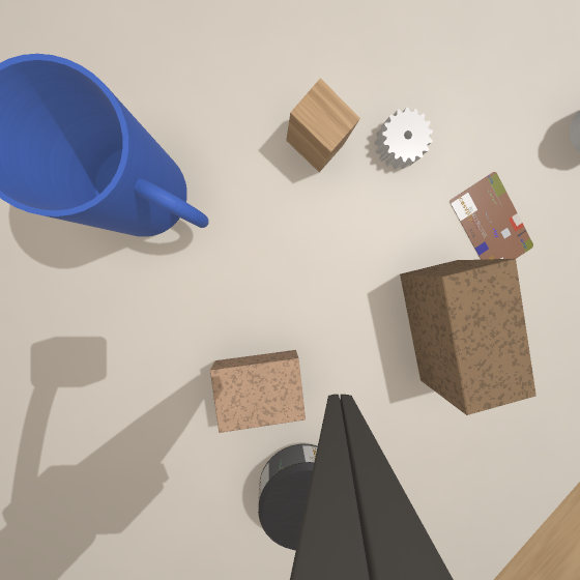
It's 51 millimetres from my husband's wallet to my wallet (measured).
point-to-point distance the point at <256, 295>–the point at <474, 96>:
278 millimetres
